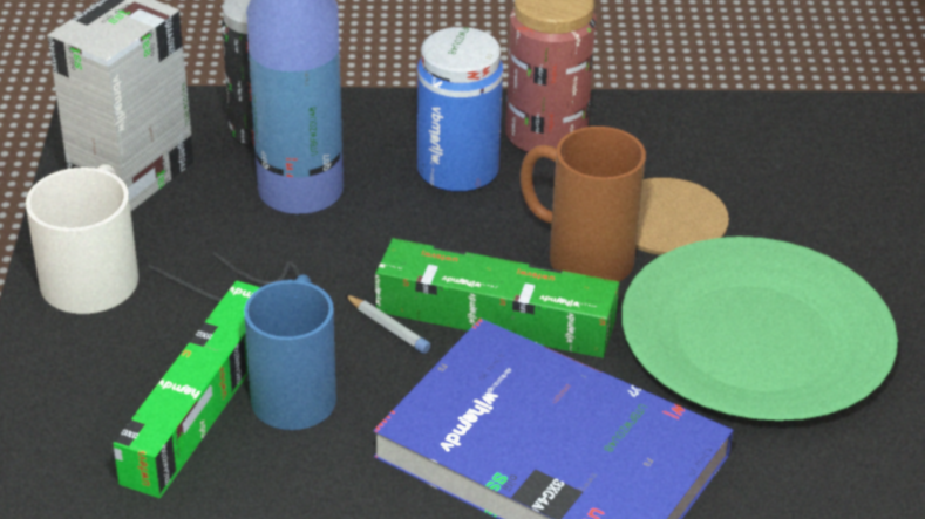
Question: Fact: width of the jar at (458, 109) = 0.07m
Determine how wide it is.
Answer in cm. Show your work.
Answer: True size = 7.0 cm (your figure)
No estimate is needed, so the answer is 7.0 cm.
